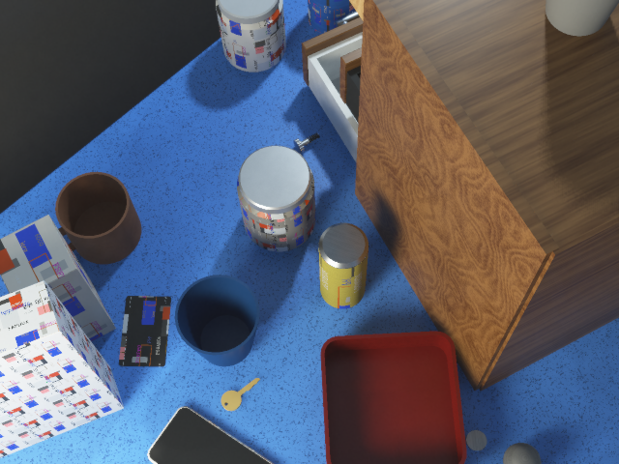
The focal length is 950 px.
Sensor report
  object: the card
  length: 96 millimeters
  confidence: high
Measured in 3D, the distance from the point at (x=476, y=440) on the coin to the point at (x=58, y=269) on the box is 556 millimeters.
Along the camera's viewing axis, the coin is 1199 millimeters out.
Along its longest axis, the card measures 96 millimeters.
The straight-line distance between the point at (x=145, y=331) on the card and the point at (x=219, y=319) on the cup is 100 millimeters.
